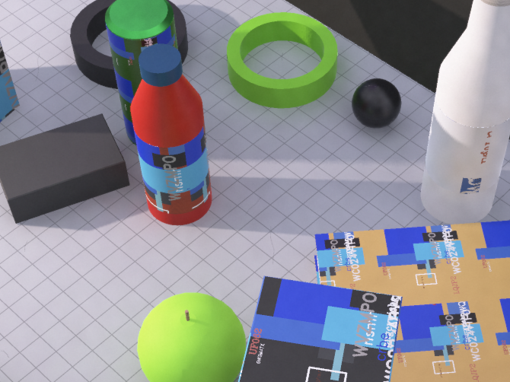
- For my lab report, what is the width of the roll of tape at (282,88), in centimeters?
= 9.8
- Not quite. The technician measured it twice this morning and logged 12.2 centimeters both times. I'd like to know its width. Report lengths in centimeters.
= 12.2
